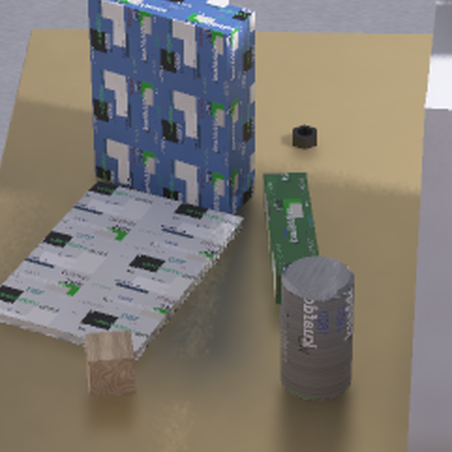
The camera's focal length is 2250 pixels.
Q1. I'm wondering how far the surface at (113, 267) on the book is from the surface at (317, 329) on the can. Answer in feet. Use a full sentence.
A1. Measured in 3D, the distance from the surface at (317, 329) on the can to the surface at (113, 267) on the book is 1ft.

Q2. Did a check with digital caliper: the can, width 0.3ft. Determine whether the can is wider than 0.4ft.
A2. No

